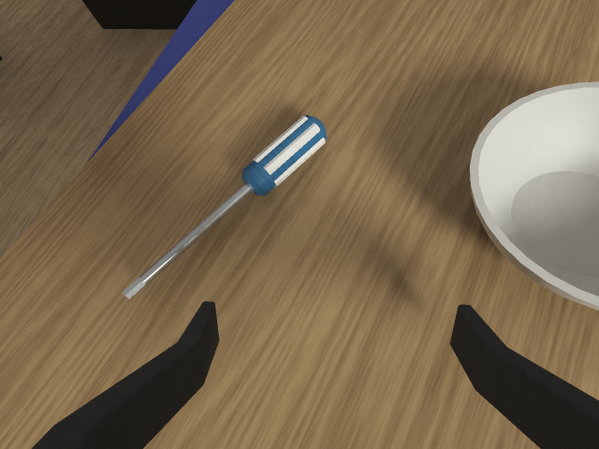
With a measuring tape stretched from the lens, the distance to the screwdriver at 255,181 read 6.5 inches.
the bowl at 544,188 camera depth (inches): 5.8
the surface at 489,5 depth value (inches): 8.5
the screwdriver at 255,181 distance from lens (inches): 6.5
